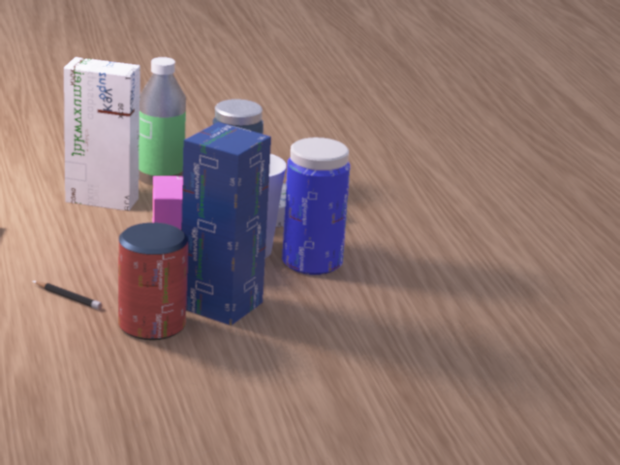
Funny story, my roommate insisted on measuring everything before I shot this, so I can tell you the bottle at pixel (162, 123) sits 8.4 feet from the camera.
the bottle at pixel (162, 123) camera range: 8.4 feet
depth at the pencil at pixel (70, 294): 7.3 feet
